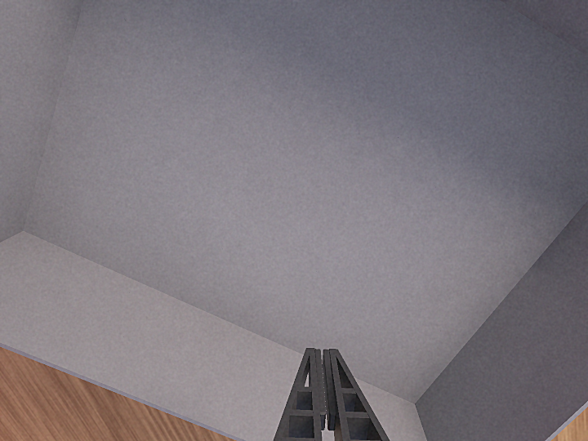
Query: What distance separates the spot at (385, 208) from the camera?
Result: Roughly 0.23m.
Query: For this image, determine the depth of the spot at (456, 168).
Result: Depth: 0.22m.
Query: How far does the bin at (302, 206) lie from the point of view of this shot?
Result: The depth is 0.232m.
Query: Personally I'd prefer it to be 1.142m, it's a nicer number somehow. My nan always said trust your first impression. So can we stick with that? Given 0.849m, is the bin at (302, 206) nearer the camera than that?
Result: Yes.
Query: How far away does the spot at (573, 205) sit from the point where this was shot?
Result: About 0.225m.
